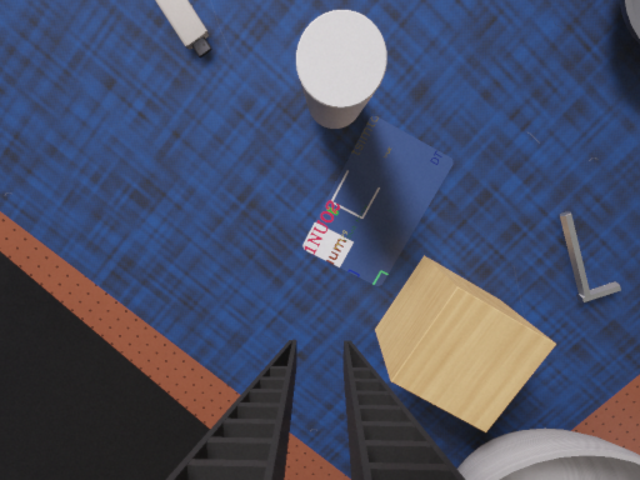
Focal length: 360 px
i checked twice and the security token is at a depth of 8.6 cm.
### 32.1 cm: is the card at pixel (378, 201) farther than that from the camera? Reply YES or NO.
NO

